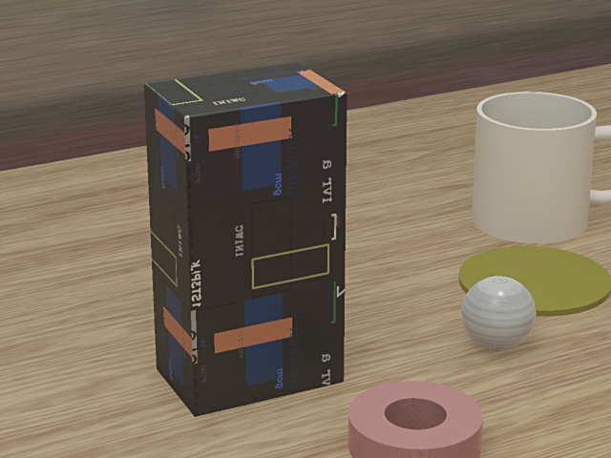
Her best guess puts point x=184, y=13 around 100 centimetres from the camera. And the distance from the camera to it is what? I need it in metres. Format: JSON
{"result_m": 1.252}
